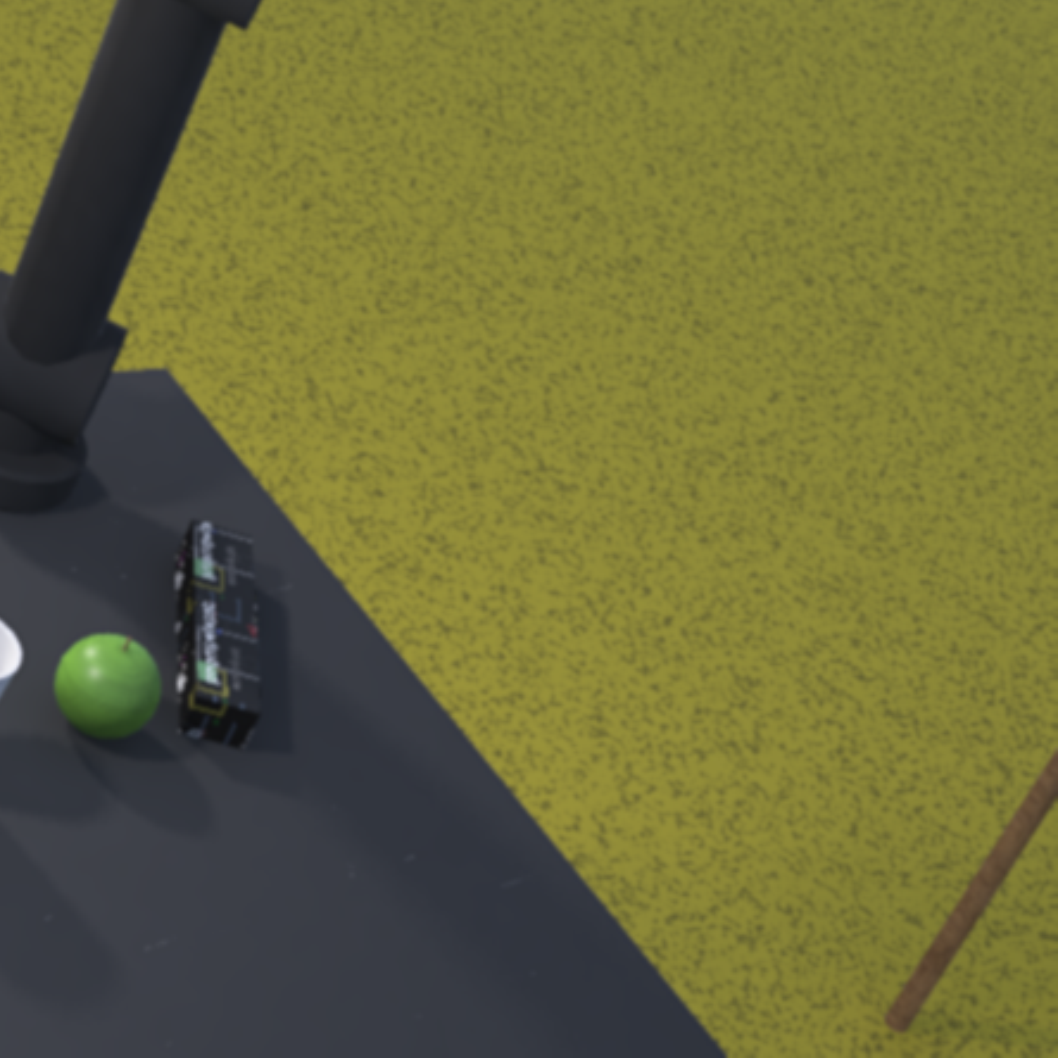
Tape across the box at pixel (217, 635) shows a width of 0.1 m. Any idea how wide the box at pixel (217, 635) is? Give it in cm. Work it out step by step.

Physical size = 10.0 cm (given)
There's nothing to calculate: the width is 10.0 cm.
